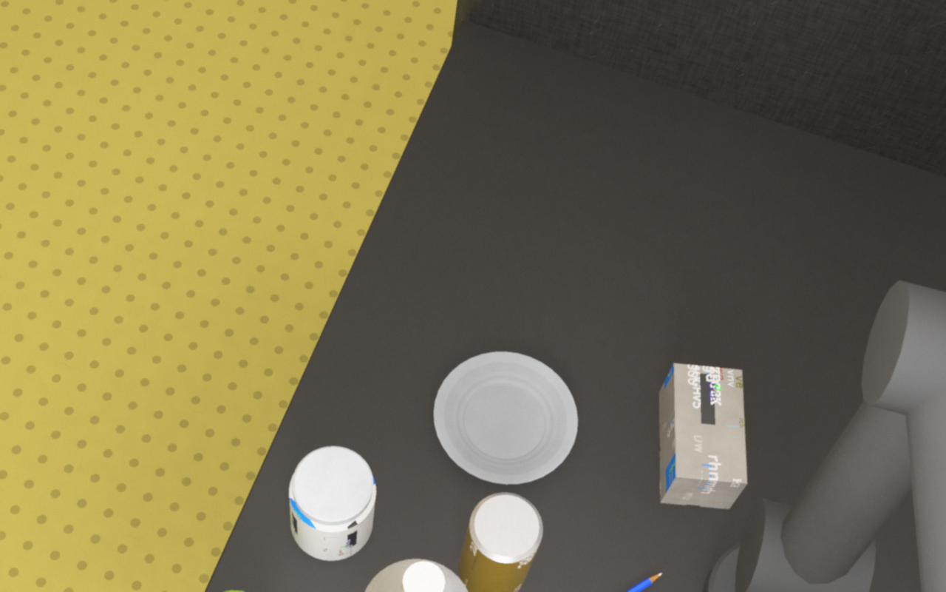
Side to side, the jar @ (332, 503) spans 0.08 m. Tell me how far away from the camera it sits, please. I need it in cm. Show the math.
Real size = 8.0 cm (your figure)
Edge pixels: (290, 503), (374, 503)
Size in the image = 374 − 290 = 84 px
Focal length ≈ 1370 px
Depth = focal length × real size ÷ size in the image = 1370 × 8.0 ÷ 84 = 130.5 cm
